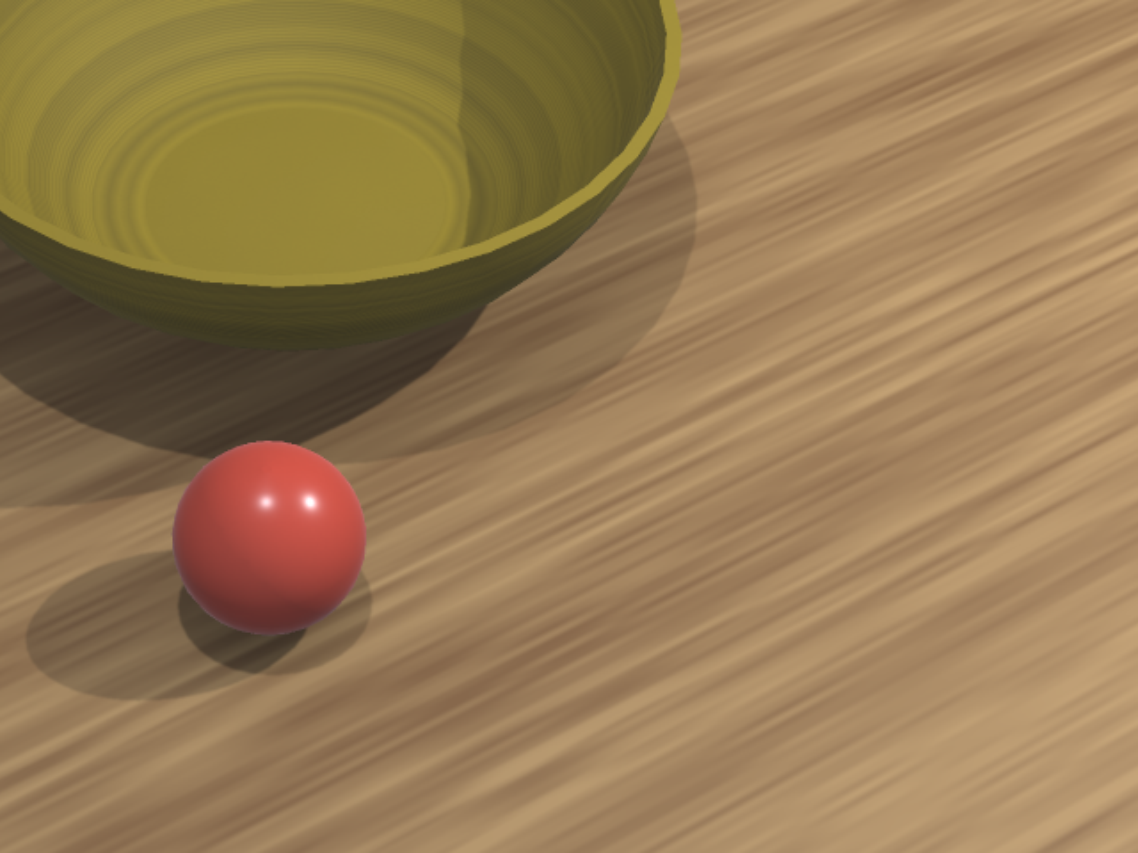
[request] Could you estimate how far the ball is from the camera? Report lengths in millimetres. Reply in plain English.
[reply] In camera coordinates, the ball has a depth of 560 millimeters.
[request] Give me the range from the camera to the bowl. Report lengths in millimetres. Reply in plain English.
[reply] Seen from the camera, the bowl lies at a depth of 676 millimeters.
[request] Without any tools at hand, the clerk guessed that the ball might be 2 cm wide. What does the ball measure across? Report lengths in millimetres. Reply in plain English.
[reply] In reality, the ball is 33 millimeters wide.
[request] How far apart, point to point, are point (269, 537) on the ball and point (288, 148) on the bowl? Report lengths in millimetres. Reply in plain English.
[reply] Measured in 3D, the distance from point (269, 537) on the ball to point (288, 148) on the bowl is 139 millimeters.
